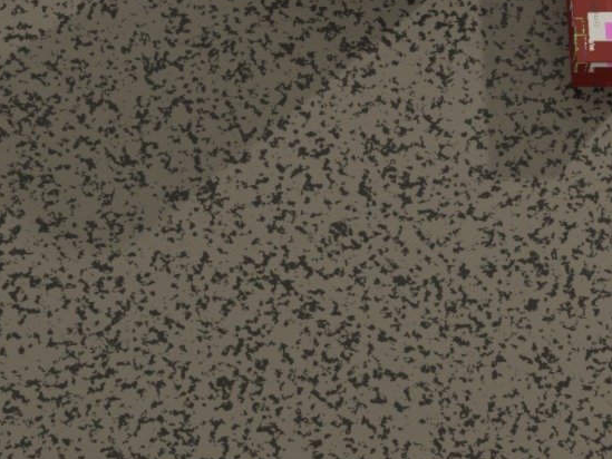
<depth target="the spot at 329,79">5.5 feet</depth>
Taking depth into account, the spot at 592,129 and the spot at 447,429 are 0.7 feet apart.
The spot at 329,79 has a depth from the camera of 5.5 feet.
